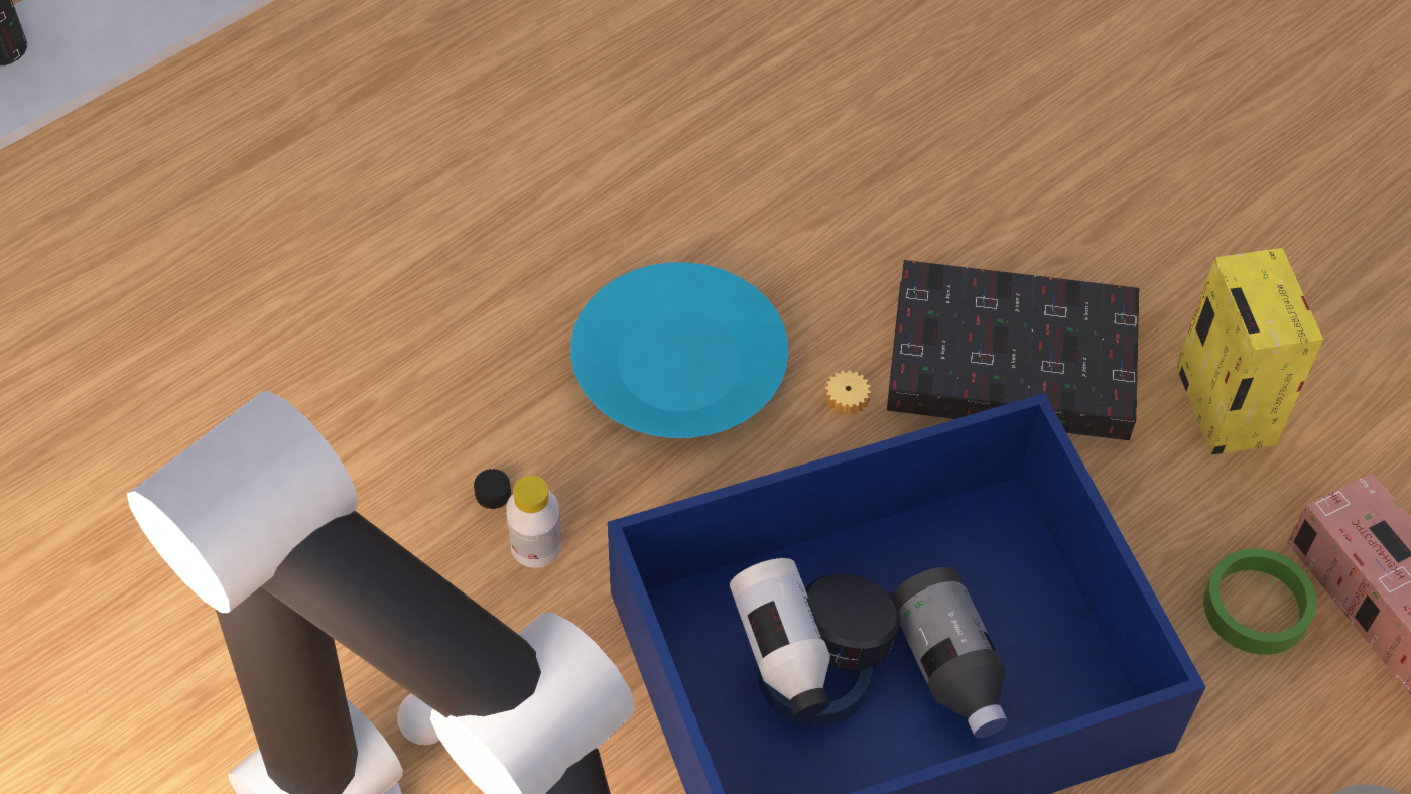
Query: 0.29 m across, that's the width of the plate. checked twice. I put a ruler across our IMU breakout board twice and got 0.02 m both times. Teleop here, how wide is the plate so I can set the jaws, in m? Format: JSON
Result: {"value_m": 0.29}
